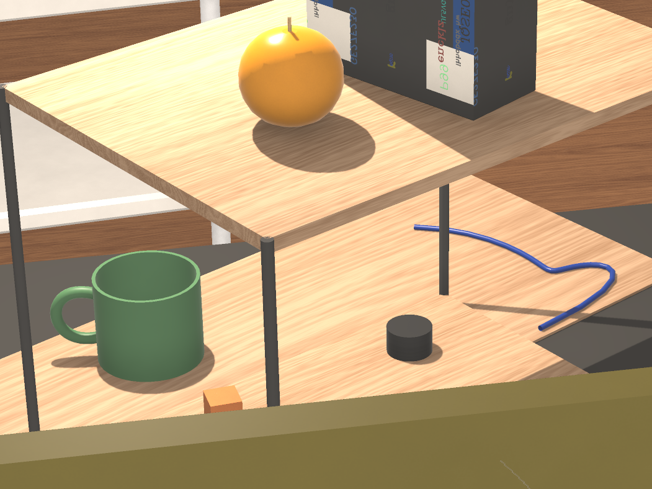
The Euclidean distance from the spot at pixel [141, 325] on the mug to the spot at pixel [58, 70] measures 30 centimeters.
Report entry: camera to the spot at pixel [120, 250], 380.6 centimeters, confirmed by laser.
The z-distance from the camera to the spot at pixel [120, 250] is 380.6 centimeters.
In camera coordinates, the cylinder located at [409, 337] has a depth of 188.4 centimeters.
